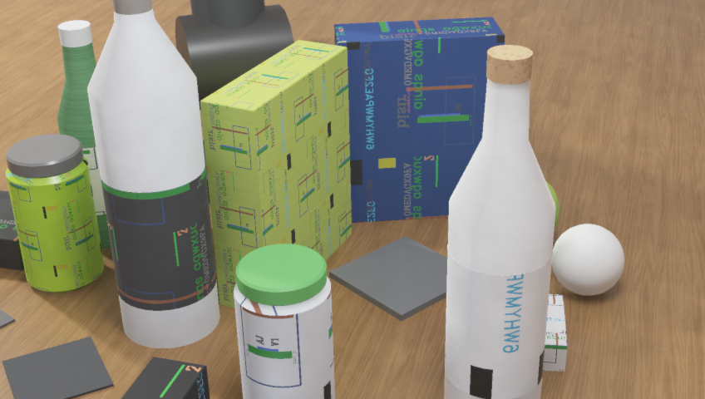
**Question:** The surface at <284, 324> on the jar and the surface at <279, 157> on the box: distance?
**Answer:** about 0.208 m

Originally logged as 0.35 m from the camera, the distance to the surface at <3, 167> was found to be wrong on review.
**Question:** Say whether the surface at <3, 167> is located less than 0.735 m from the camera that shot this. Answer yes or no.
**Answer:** no

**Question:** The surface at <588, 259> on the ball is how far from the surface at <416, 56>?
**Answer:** about 0.264 m

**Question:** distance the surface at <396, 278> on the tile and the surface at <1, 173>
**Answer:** about 0.532 m

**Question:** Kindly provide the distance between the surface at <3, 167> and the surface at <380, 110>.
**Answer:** about 0.495 m

